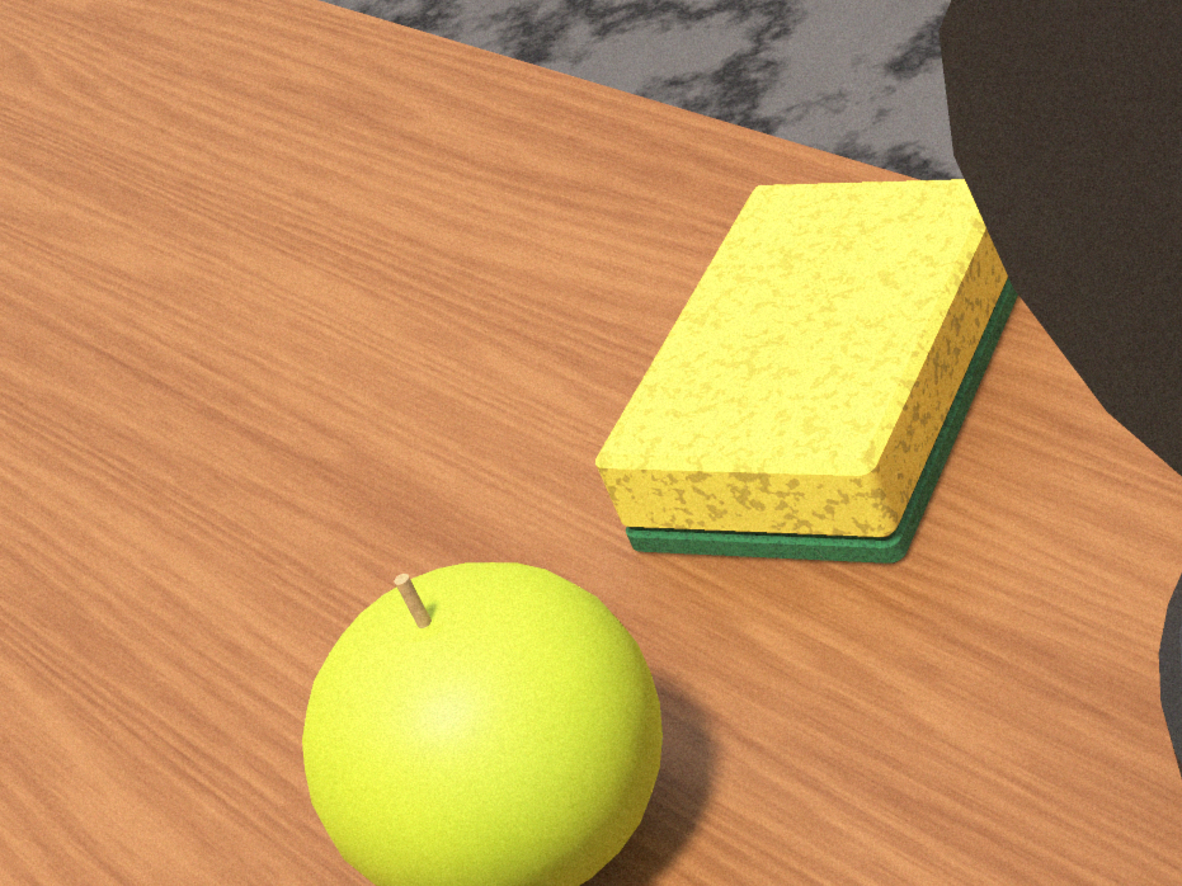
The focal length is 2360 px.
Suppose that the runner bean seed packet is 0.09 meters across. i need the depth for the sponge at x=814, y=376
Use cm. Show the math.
Real size ≈ 6.4 cm
Edges: (681, 313), (958, 433)
Apparent size = √((958 - 681)² + (433 - 313)²) = 302 px
Distance from the camera = focal length × real size / apparent size = 2360 × 6.4 / 302 = 50.0 cm
